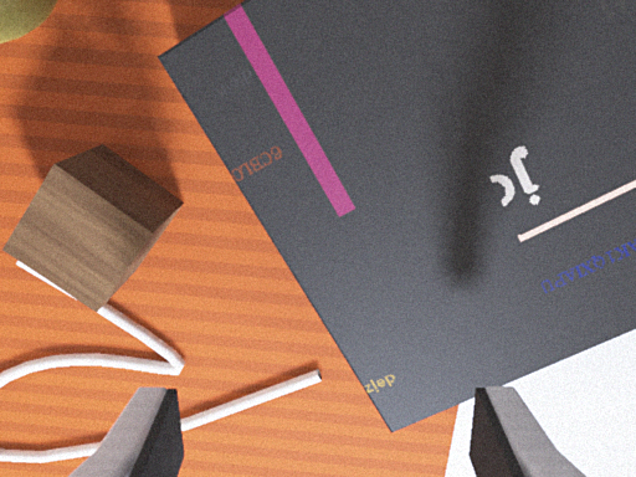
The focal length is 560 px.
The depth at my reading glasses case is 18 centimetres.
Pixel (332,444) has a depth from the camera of 18.8 centimetres.
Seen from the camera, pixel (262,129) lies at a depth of 13.4 centimetres.
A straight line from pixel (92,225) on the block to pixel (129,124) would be 3.5 centimetres long.
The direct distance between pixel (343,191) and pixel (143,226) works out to 5 centimetres.
